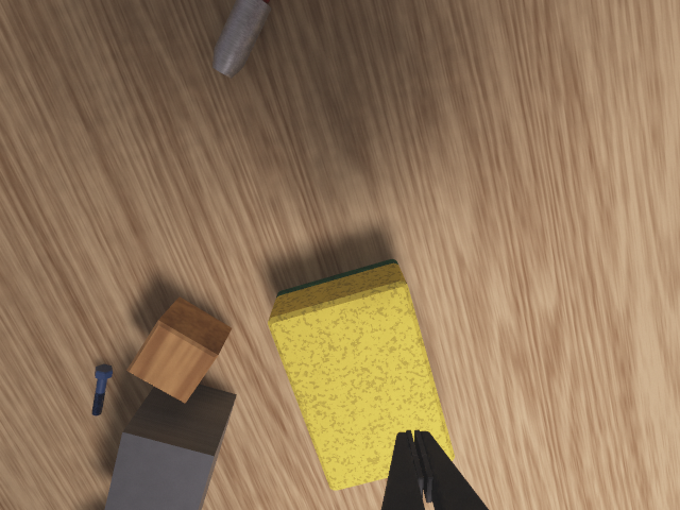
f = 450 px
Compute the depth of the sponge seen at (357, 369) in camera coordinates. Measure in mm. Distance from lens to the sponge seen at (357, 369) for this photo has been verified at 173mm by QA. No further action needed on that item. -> 173mm
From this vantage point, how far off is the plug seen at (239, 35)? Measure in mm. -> 157mm
